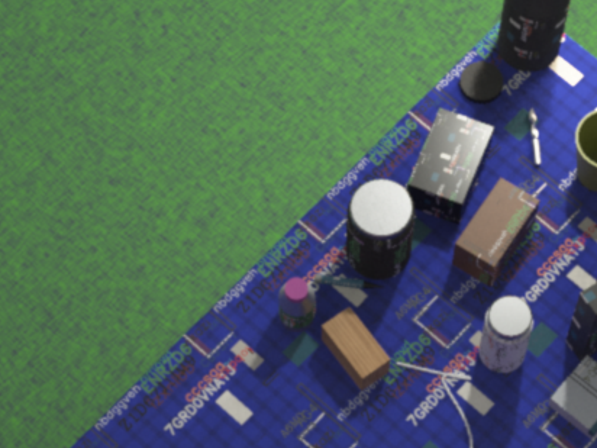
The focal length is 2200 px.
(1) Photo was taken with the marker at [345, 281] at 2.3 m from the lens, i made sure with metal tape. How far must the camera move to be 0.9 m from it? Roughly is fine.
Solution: 1.4 m.
